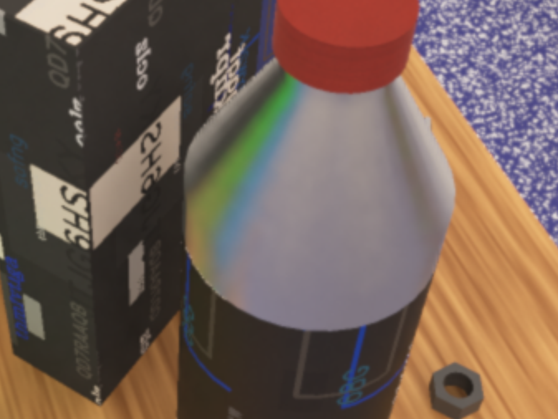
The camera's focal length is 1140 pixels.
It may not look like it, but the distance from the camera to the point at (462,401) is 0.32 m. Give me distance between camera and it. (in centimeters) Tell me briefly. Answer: 32 centimeters.
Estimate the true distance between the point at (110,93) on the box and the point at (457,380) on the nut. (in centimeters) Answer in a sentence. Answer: I get 14.6 centimeters.
